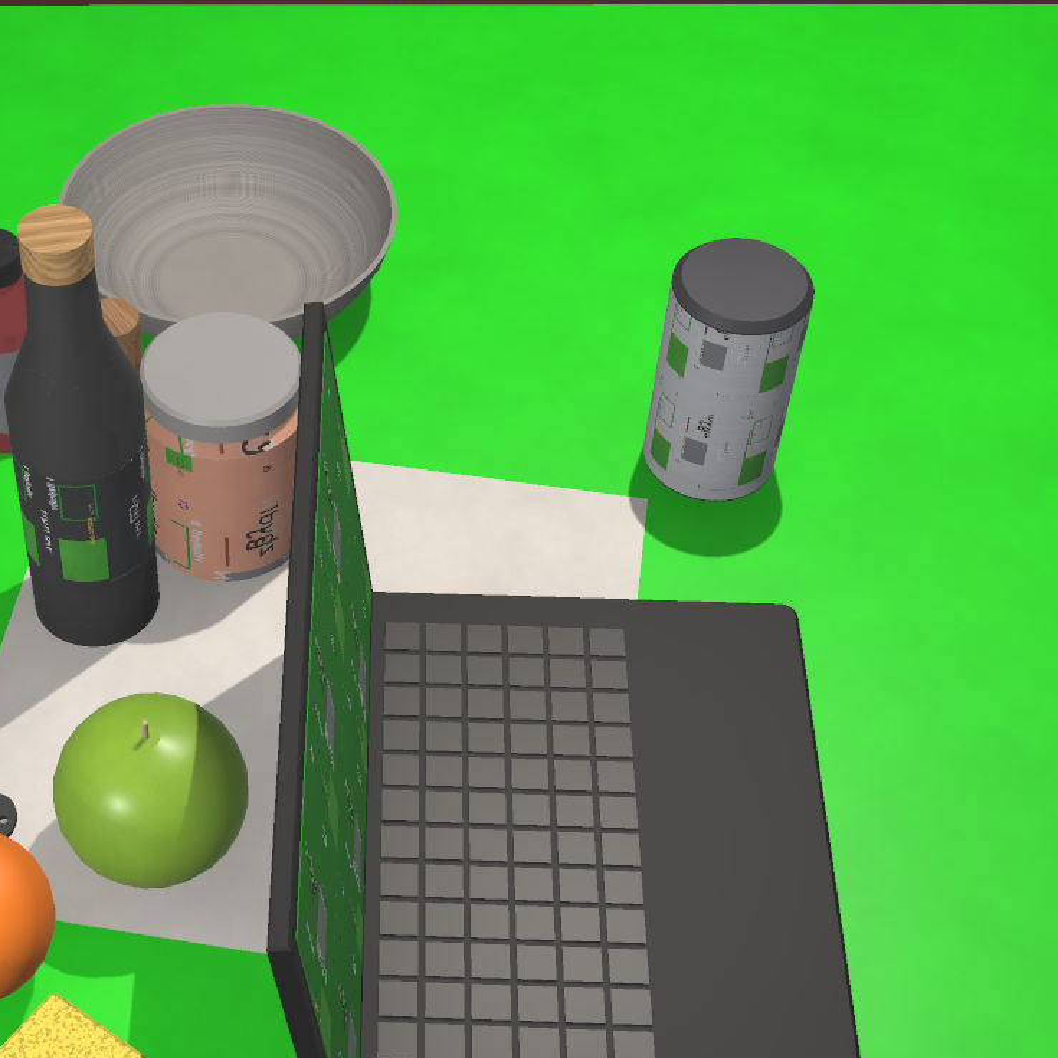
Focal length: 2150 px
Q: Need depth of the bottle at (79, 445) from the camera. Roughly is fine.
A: Around 91 centimetres.
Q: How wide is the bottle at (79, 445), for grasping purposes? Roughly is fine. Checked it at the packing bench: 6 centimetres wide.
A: 6 centimetres
